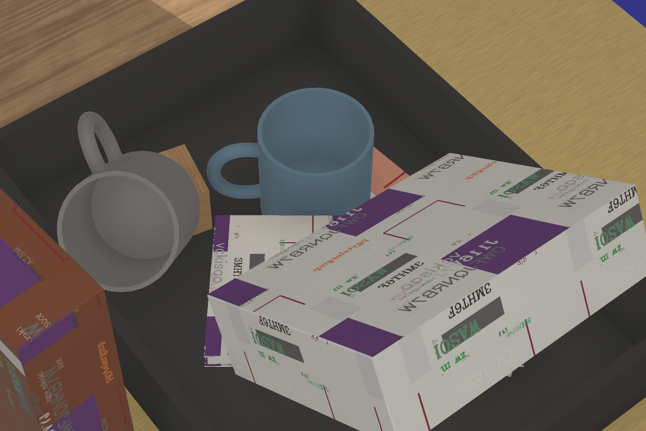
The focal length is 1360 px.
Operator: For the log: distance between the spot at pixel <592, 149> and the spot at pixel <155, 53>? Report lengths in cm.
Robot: about 33.6 centimeters
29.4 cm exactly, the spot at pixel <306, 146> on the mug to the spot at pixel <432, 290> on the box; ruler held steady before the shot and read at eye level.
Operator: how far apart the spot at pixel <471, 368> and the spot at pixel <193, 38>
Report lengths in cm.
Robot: about 38.6 centimeters
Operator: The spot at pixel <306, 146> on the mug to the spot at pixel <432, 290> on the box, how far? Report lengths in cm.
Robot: 29.4 centimeters
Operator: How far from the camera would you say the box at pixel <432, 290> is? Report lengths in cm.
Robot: about 72.9 centimeters
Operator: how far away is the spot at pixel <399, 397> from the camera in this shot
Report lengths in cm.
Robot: about 69.6 centimeters
